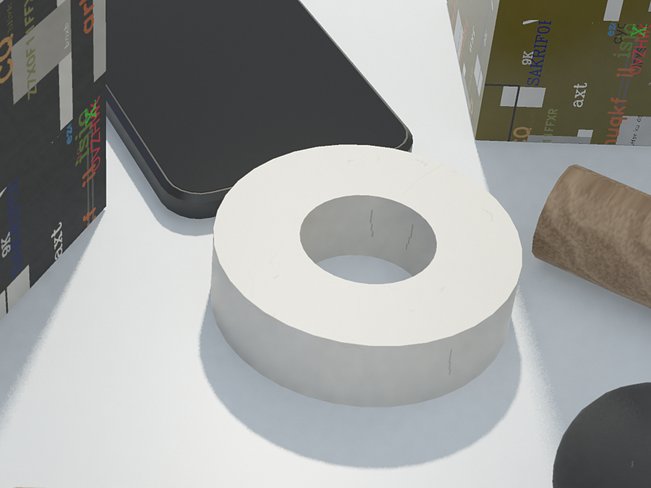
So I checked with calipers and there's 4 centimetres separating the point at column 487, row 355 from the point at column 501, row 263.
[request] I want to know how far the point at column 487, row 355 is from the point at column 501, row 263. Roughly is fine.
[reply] That's given as 4 centimetres.
